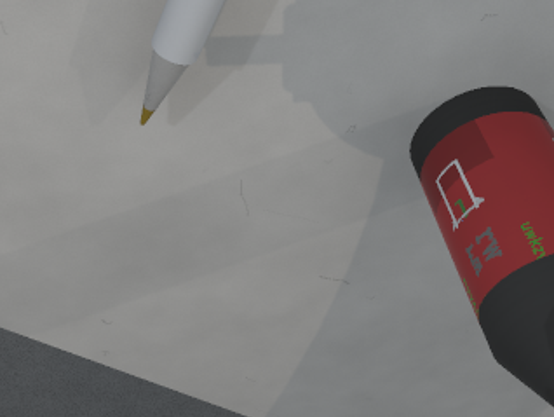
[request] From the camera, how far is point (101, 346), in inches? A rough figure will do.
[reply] 15
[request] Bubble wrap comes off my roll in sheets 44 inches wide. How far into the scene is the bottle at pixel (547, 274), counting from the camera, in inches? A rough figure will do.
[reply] 10
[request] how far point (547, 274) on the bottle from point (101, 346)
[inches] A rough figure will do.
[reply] 9
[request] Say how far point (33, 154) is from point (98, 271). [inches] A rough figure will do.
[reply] 3
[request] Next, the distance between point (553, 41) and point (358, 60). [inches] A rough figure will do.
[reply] 3
